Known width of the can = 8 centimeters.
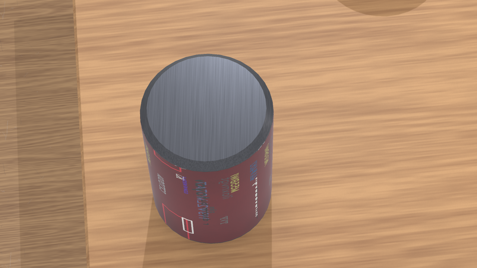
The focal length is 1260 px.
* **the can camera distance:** 77 centimeters
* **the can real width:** 8 centimeters
